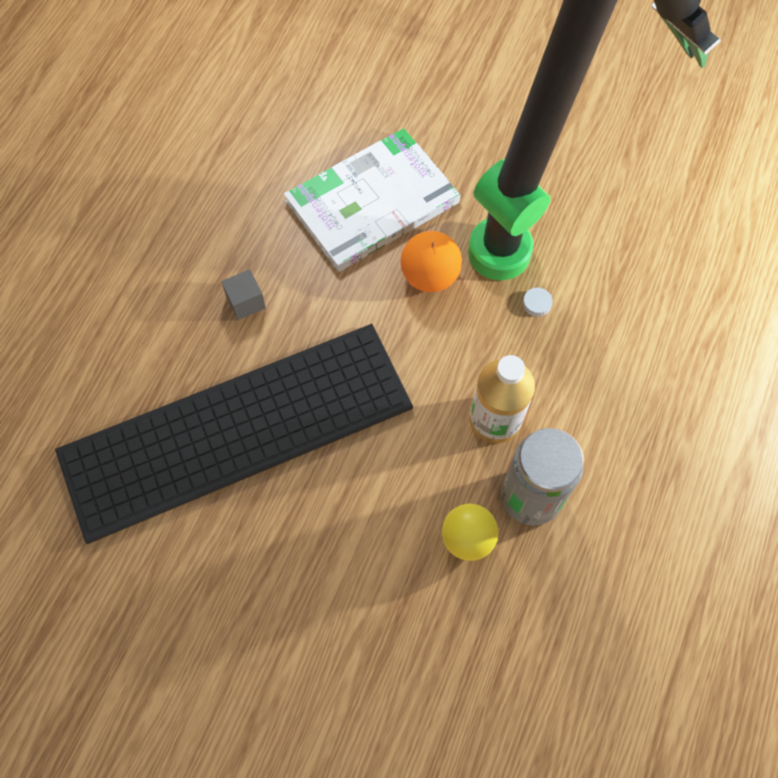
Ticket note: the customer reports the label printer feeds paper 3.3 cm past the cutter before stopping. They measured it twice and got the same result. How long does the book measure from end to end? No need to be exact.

Roughly 21 cm at its longest.

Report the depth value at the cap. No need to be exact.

Somewhere near 124 cm.

